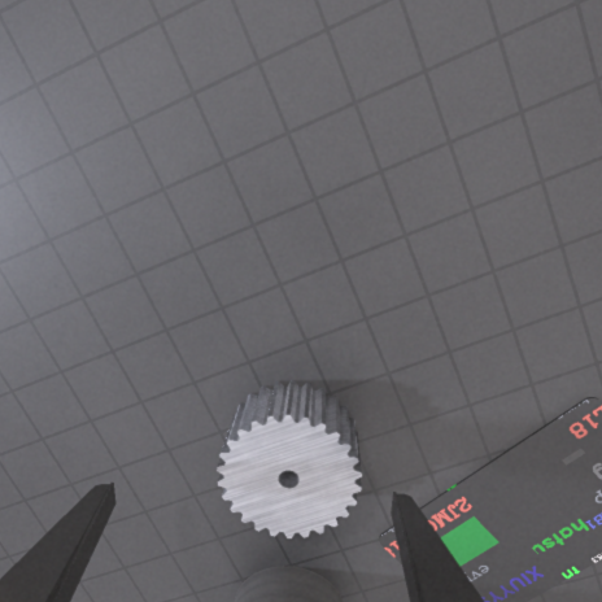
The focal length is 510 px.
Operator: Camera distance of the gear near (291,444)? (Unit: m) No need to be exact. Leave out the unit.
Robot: 0.14
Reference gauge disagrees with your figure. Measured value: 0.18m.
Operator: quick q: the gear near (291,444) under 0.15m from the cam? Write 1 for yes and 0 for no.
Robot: 0
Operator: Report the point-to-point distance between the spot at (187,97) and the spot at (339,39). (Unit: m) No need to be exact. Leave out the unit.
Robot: 0.05
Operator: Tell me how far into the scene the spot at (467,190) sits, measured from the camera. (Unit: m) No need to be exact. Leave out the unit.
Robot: 0.17
